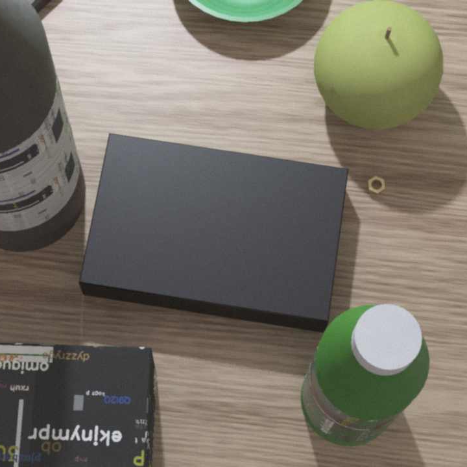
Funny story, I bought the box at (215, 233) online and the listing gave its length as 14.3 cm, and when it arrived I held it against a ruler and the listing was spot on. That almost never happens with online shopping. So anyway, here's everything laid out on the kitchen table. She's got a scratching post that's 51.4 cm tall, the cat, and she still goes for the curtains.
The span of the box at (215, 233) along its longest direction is 14.3 cm.
